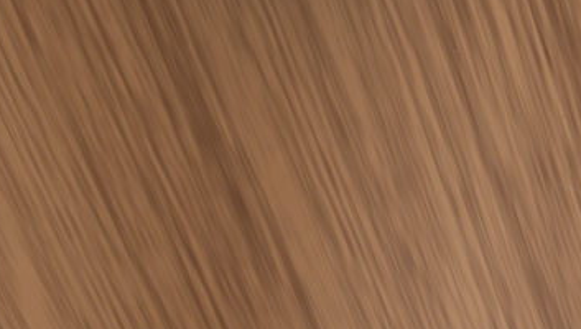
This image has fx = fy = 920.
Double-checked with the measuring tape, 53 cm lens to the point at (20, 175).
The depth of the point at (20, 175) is 53 cm.
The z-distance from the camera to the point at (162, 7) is 50.4 cm.
